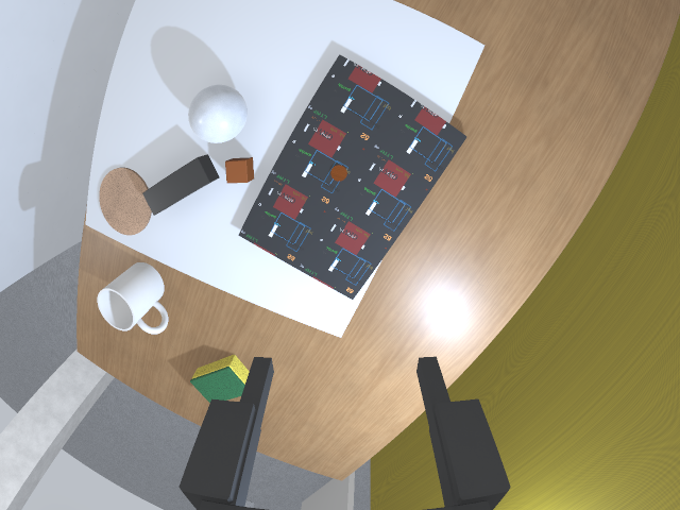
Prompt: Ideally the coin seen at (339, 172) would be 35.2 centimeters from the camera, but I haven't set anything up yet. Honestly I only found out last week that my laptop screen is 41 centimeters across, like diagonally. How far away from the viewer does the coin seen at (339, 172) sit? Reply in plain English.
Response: About 37.1 centimeters.

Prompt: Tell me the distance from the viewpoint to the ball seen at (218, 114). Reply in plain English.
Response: 30.4 centimeters, roughly.

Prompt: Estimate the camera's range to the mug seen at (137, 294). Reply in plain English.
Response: About 39.7 centimeters from the camera.

